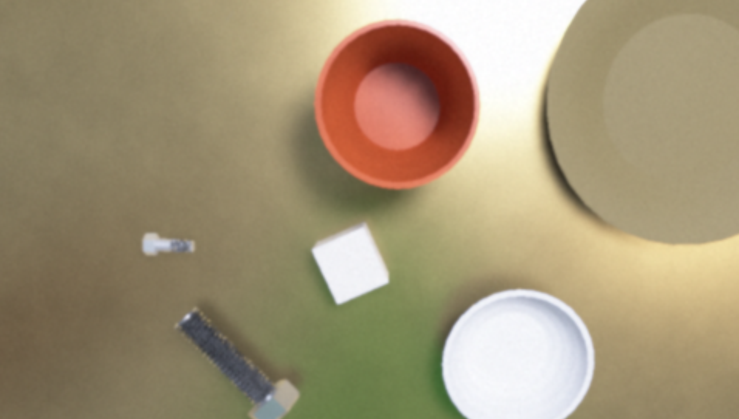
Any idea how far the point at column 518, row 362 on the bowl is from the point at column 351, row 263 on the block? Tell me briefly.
It comes to 0.136 metres.

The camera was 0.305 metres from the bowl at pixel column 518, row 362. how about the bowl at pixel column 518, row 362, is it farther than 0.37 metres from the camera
no

